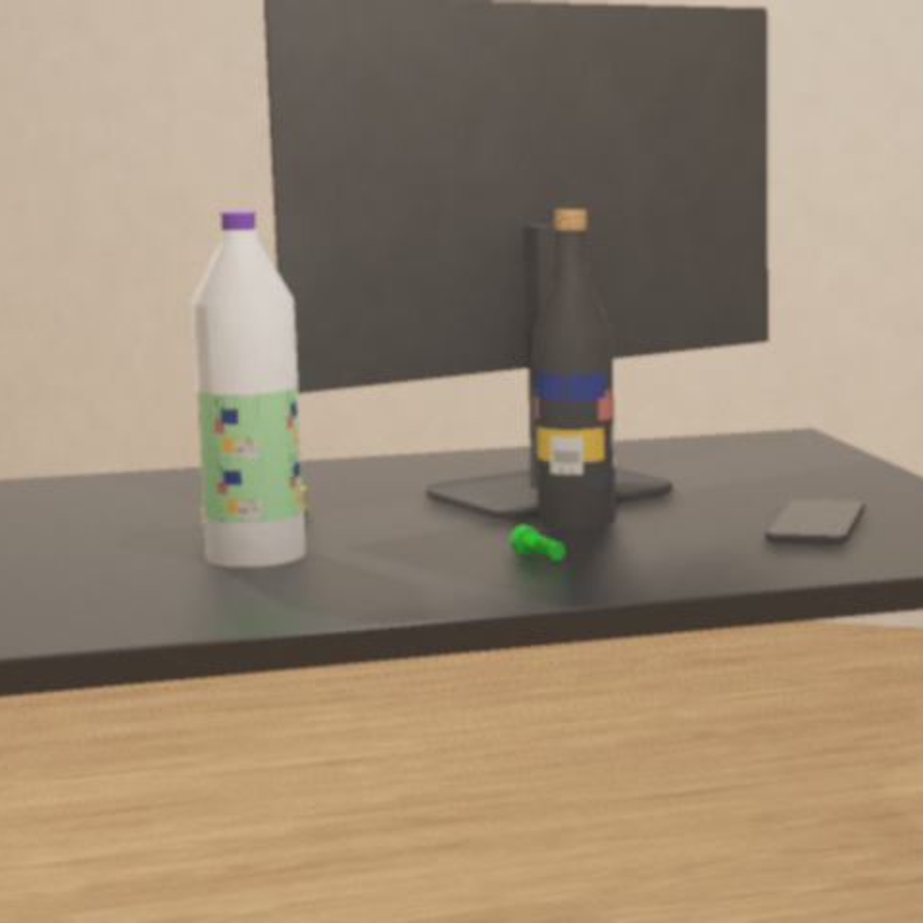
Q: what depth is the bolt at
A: 1.77 m.
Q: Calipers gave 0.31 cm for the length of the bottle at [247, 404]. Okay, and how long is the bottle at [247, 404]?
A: It looks closer to 0.31 m, so I'd double-check that 0.31 cm.
